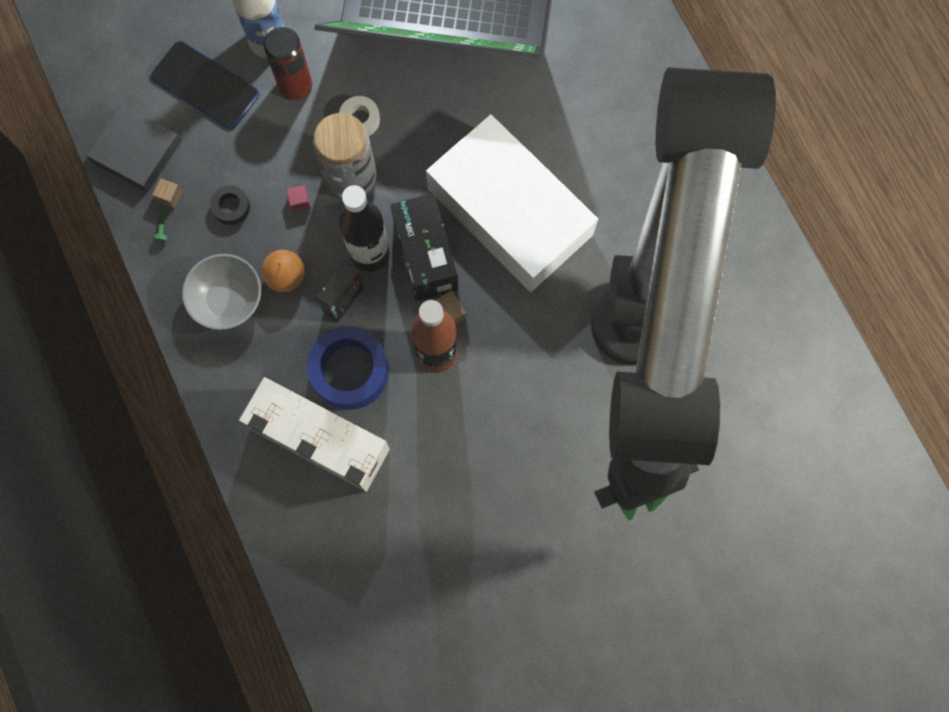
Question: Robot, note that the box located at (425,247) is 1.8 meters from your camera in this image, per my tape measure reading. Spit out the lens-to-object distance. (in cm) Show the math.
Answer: Depth = 180.0 cm, as given
So the depth is 180.0 cm.
